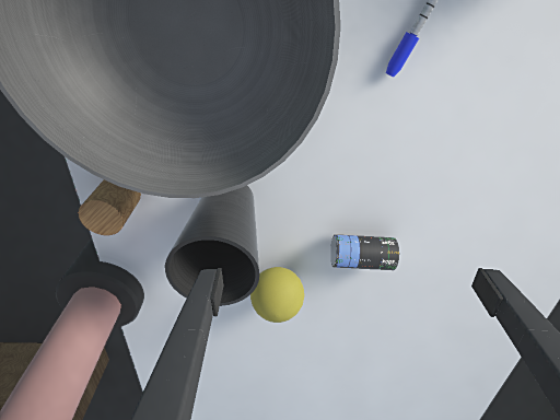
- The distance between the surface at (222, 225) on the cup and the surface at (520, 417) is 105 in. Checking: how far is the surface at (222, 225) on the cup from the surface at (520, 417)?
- 105 in
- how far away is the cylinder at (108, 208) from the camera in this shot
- 14 in
